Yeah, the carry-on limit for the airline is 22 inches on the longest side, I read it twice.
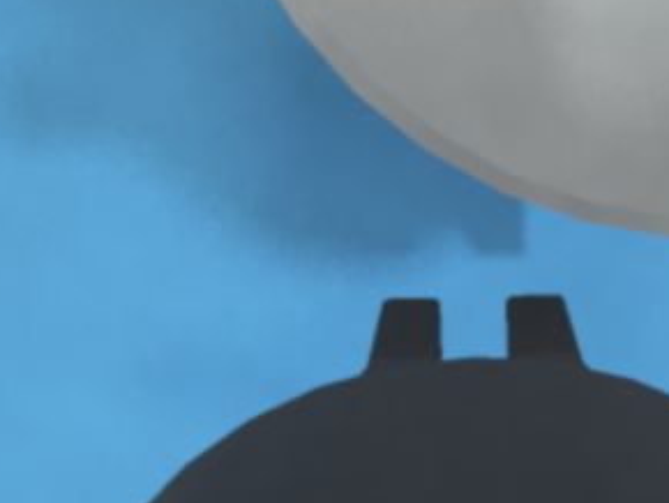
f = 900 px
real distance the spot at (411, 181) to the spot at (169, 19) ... 2.1 inches
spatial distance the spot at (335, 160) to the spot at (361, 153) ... 0.2 inches
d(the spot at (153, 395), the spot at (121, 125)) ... 2.2 inches
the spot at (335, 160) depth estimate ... 6.7 inches
